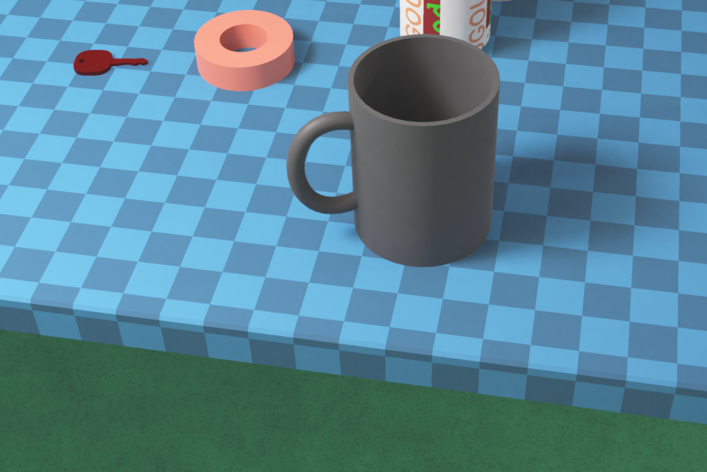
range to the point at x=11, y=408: 139.3 centimetres
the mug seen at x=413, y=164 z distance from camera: 61.8 centimetres
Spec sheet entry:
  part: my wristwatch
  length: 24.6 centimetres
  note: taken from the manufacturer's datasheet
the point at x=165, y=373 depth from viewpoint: 142.2 centimetres
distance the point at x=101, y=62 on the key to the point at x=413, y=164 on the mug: 29.1 centimetres
